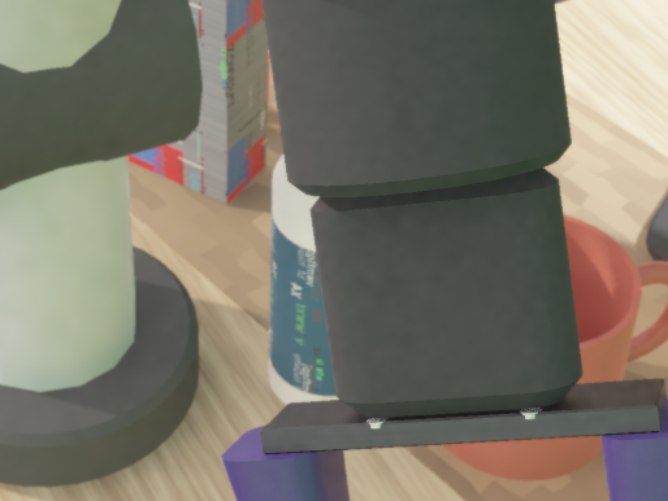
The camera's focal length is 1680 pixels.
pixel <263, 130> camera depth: 88 centimeters.
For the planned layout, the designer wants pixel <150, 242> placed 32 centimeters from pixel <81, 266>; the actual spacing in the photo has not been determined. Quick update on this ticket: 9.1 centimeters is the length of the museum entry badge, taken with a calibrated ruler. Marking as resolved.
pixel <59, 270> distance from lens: 69 centimeters.
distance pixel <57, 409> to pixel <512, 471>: 20 centimeters.
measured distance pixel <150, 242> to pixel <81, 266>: 17 centimeters.
